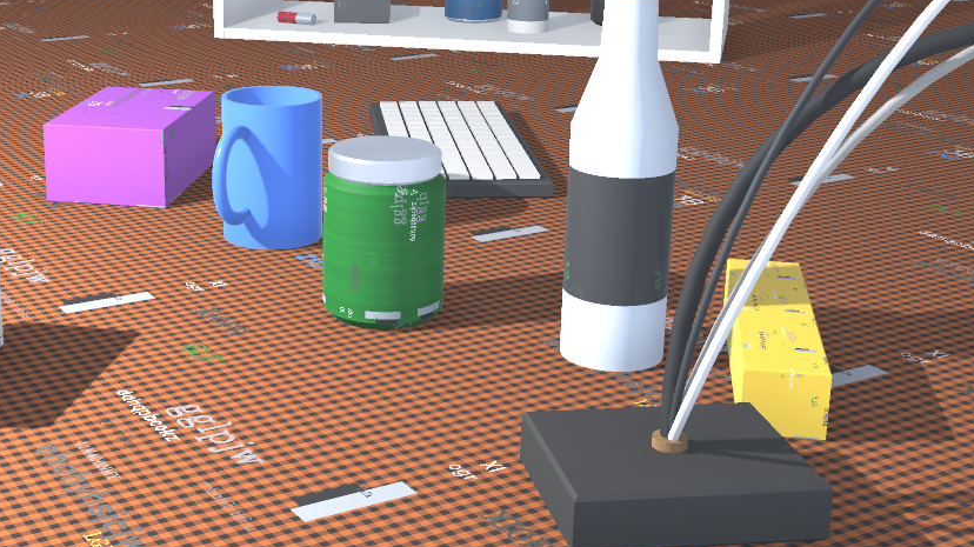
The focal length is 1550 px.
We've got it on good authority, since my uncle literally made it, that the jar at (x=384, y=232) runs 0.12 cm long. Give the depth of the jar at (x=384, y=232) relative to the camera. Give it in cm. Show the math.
0.12 cm can't be right, so I'll go by the picture.
Physical span ≈ 12.0 cm
Opposite edges: (384, 135), (384, 328)
Span in the image = 328 - 135 = 193 px
Distance from the camera = focal length · physical span / span in the image = 1550 · 12.0 / 193 = 96.4 cm
